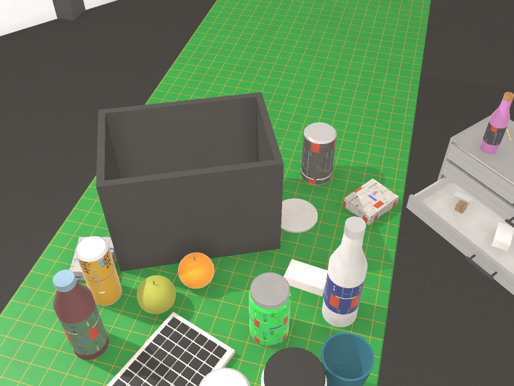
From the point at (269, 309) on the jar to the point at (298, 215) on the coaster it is 12.3 in.
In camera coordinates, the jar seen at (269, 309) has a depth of 33.6 in.
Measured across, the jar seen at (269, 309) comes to 2.5 in.
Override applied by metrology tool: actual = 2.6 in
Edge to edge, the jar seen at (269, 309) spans 2.6 in.
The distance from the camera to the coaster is 47 in.
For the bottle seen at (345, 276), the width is 2.4 in.
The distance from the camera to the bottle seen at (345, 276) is 35.7 in.
